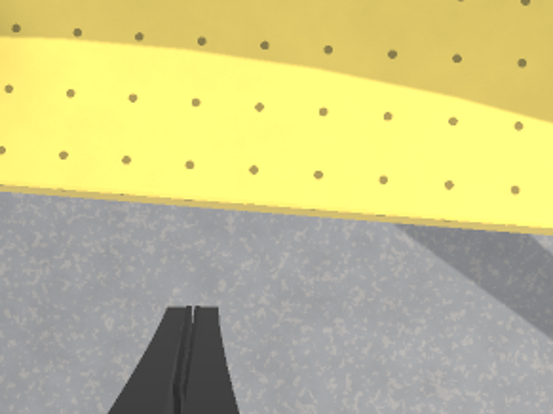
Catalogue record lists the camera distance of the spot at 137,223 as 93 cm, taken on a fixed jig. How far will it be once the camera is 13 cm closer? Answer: 80 cm
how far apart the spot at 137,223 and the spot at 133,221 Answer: Approximately 0.5 cm
